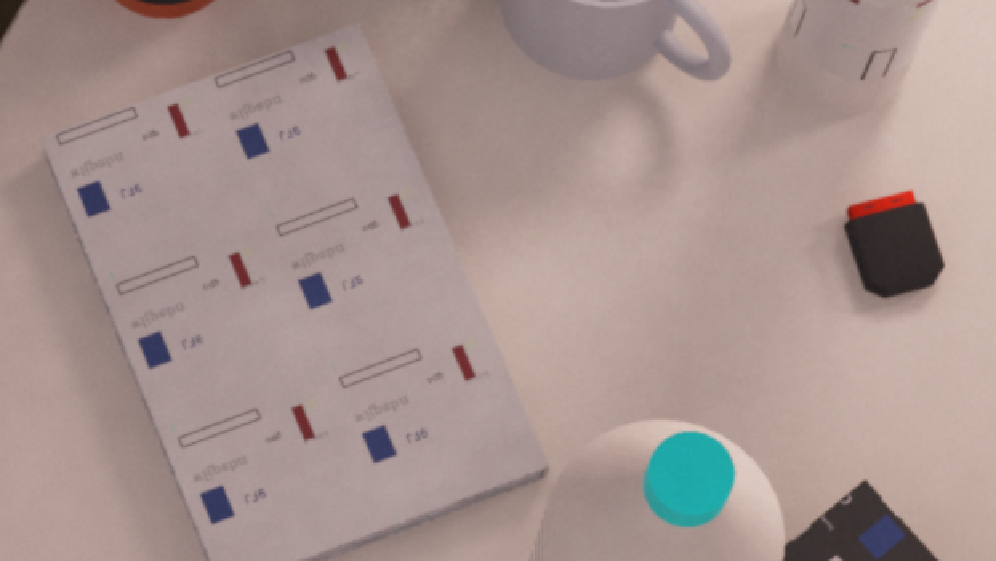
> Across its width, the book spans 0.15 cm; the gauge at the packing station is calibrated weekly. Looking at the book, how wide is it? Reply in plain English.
0.15 cm can't be right. It looks like about 0.15m.
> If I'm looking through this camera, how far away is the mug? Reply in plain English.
About 1.48m from the camera.
